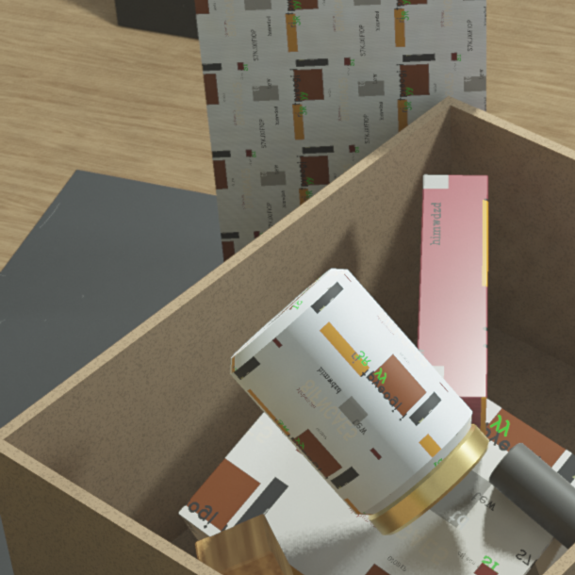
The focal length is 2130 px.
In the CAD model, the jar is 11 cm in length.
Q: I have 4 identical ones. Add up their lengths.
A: 44 cm
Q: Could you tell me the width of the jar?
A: 7.1 cm
